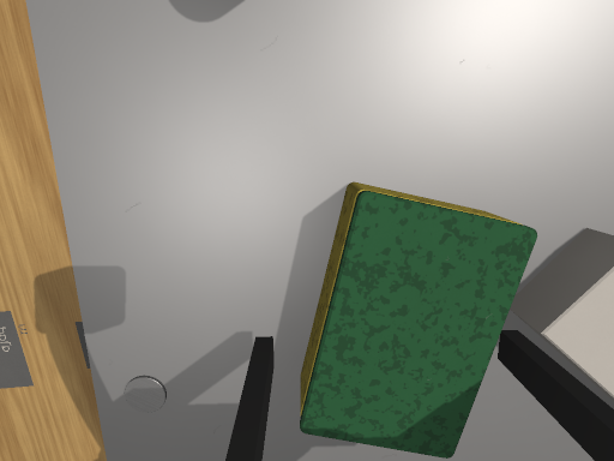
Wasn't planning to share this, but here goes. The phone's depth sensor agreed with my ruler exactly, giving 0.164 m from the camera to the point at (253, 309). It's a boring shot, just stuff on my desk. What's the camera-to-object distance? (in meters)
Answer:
0.164 m
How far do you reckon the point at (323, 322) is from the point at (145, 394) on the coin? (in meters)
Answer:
About 0.103 m
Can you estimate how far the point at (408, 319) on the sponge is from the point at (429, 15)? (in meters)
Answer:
About 0.117 m
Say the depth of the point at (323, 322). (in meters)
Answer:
About 0.136 m
